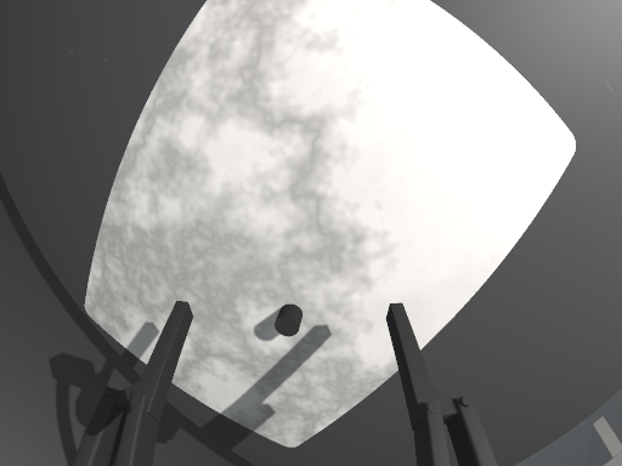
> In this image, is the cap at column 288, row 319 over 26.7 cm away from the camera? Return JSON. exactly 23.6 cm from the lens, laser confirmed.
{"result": false}
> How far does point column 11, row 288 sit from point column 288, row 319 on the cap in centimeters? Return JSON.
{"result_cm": 80.6}
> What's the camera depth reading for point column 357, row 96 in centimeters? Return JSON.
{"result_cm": 20}
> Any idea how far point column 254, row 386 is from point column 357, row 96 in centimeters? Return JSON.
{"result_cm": 30.4}
